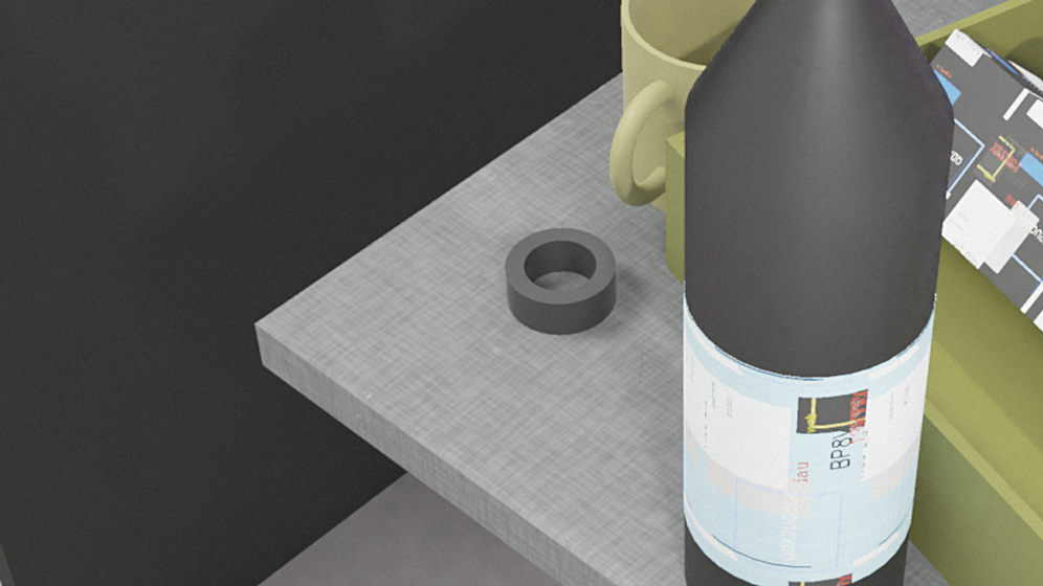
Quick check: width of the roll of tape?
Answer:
It's about 4.7 centimeters across.
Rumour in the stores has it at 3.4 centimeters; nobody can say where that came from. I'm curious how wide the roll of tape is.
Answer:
The roll of tape: about 4.7 centimeters.
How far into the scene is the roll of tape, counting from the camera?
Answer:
Depth: 100.2 centimeters.
